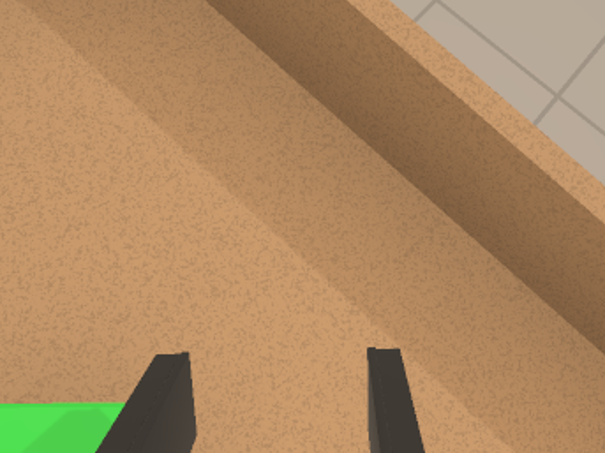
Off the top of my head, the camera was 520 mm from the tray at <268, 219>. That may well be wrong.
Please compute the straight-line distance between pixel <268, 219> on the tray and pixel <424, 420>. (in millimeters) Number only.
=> 66
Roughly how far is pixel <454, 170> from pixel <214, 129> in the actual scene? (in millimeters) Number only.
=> 66
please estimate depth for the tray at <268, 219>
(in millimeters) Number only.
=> 178
